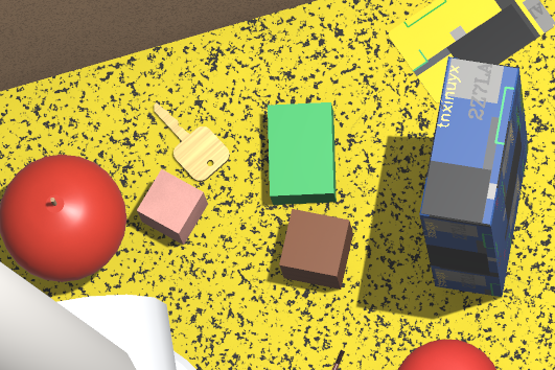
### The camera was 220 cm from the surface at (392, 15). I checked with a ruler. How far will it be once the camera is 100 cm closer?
120 cm

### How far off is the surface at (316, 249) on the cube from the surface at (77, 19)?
16 cm

